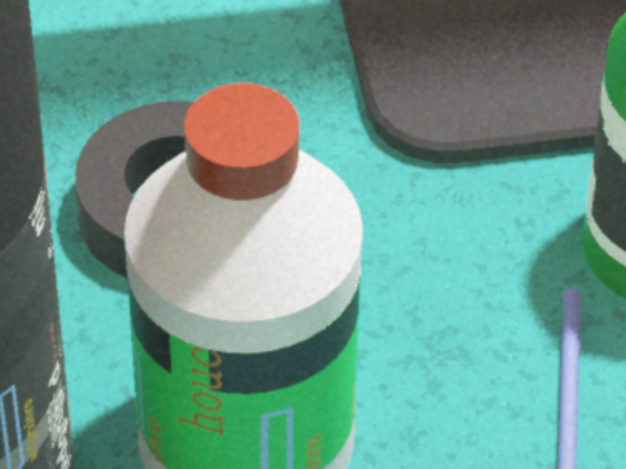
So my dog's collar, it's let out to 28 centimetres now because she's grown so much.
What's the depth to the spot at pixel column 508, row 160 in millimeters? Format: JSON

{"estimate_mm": 848}

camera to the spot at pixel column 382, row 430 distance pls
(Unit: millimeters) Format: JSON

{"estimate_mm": 775}

